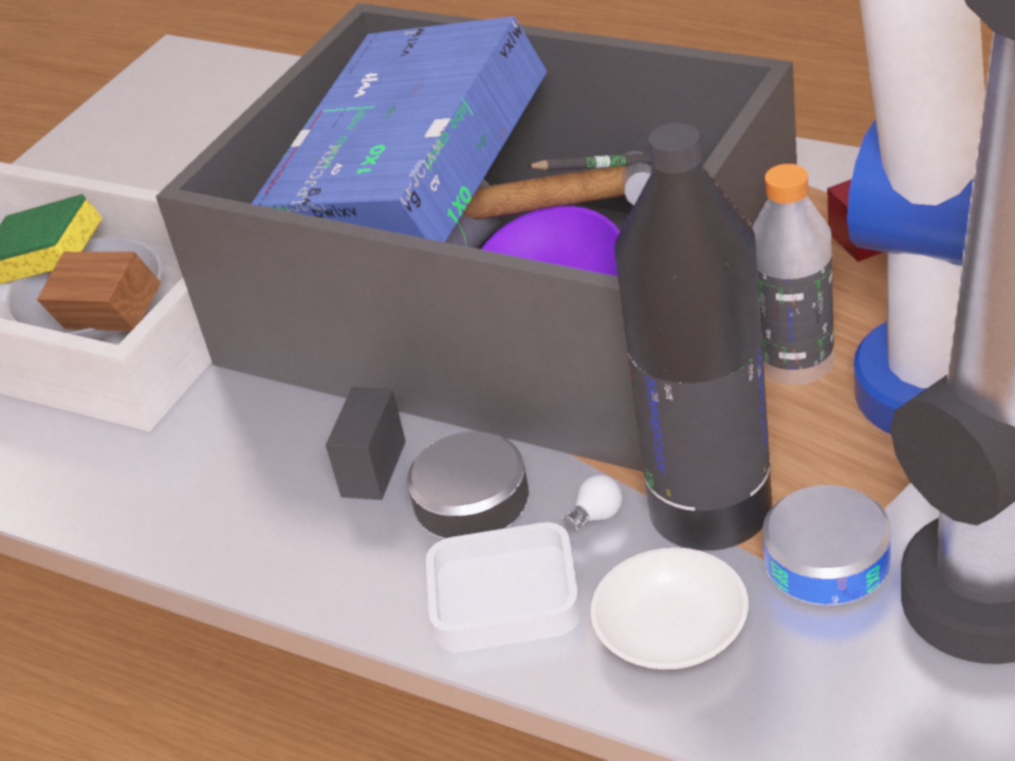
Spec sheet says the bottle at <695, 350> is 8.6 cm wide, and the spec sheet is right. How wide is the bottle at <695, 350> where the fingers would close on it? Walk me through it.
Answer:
True span ≈ 8.6 cm (your figure)
No estimate is needed, so the answer is 8.6 cm.
